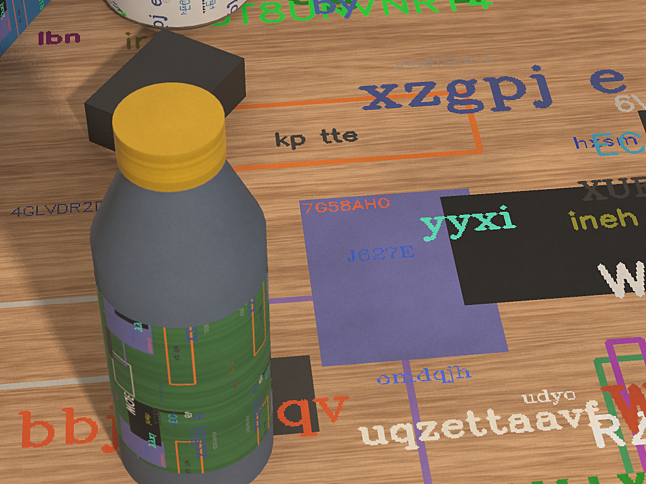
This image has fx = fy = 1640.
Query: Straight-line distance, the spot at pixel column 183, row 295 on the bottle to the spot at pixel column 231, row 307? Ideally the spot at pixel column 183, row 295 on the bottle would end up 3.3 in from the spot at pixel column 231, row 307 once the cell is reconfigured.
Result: 0.7 in
